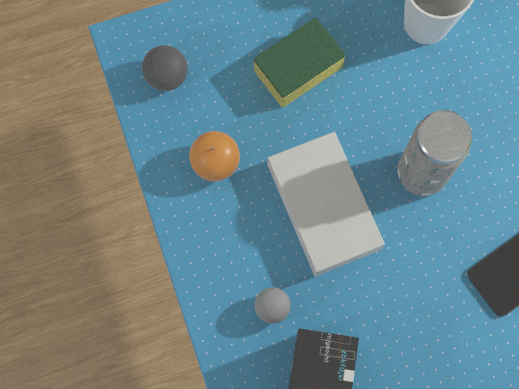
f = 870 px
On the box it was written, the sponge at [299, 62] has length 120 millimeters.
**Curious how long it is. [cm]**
12 cm

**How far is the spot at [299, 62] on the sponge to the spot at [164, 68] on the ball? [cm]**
19.1 cm

